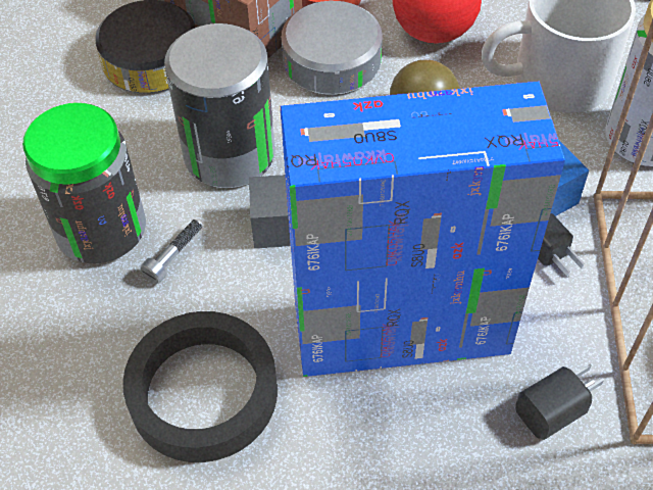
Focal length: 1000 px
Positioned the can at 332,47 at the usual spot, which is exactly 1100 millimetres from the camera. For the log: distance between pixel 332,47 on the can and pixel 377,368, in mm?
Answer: 380
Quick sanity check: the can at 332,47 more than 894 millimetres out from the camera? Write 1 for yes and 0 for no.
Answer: 1
